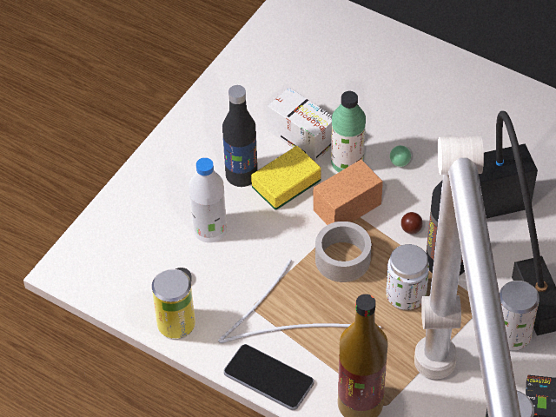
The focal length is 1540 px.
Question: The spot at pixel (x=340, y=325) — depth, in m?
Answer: 2.64 metres

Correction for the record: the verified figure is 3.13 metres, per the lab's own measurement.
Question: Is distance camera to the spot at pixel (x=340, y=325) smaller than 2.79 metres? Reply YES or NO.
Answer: NO

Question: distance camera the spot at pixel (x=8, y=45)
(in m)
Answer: 4.78 metres

